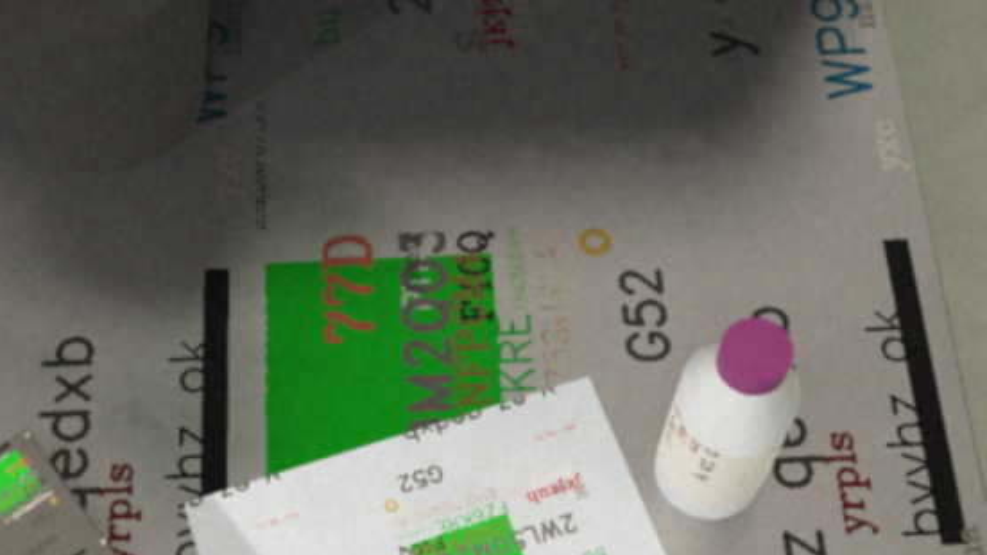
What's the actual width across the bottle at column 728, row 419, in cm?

5 cm.

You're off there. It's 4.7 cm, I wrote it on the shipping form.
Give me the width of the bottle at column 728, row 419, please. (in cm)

4.7 cm.

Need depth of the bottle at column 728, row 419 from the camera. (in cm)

61.9 cm.

